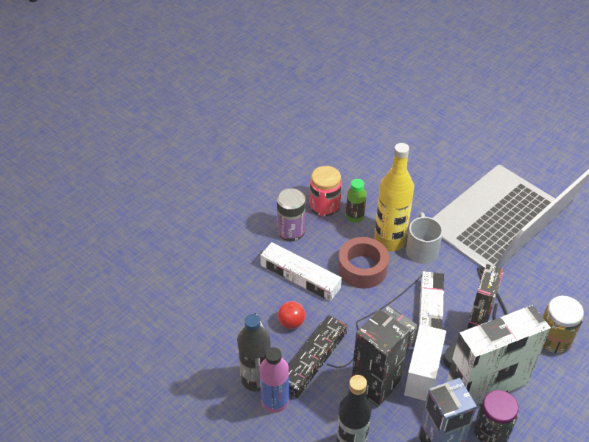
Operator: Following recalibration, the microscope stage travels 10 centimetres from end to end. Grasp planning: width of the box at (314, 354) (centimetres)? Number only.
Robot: 5
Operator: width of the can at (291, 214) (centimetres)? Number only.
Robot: 6
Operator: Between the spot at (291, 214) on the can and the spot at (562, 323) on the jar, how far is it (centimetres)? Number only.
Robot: 64
